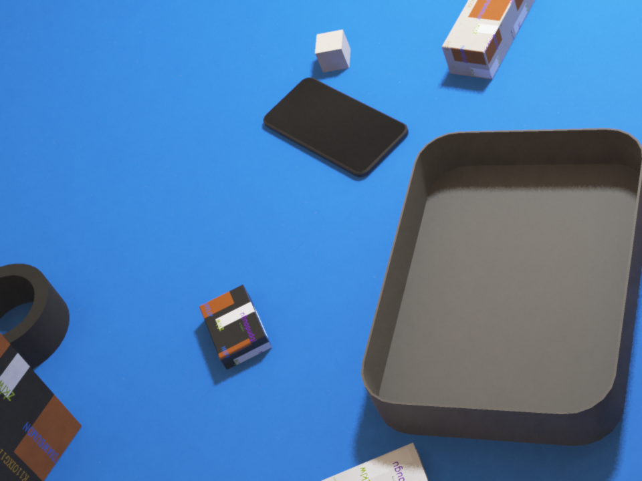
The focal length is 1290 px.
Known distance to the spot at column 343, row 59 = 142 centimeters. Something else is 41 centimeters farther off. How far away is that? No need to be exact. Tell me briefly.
That comes to 183 centimeters.

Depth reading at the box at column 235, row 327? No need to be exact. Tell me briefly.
The camera is 122 centimeters from the box at column 235, row 327.

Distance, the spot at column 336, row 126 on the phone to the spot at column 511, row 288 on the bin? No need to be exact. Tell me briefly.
30 centimeters

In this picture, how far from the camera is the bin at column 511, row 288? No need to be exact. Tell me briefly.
It's 118 centimeters away.

